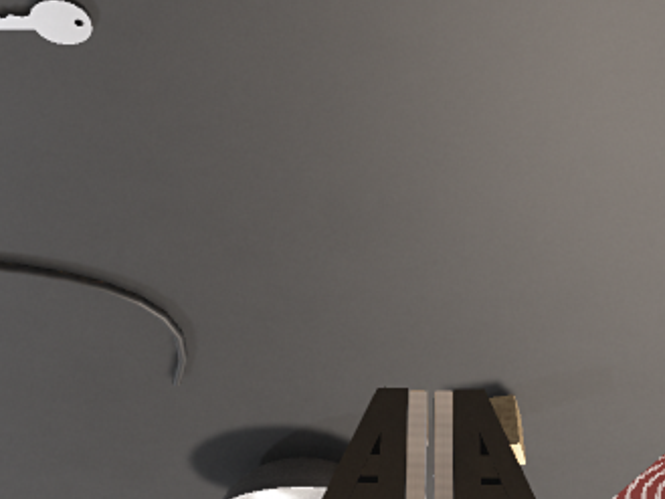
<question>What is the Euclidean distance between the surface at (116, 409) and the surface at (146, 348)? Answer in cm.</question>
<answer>9.4 centimetres</answer>
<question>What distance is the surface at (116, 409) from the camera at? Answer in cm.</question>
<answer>70.4 centimetres</answer>
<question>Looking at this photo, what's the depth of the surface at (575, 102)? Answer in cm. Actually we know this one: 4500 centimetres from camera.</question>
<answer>Roughly 43.6 centimetres. The 4500 centimetres figure must have the wrong number or unit.</answer>
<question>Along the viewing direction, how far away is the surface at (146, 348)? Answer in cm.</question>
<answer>63.2 centimetres</answer>
